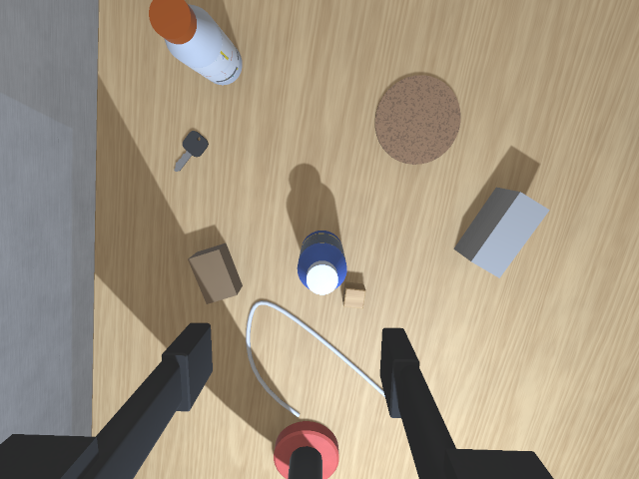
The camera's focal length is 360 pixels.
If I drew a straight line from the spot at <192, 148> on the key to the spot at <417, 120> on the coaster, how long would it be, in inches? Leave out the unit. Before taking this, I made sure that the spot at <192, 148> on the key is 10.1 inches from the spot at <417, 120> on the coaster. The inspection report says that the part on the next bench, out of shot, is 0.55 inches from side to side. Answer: 10.1
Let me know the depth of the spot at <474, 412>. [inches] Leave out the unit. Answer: 19.4
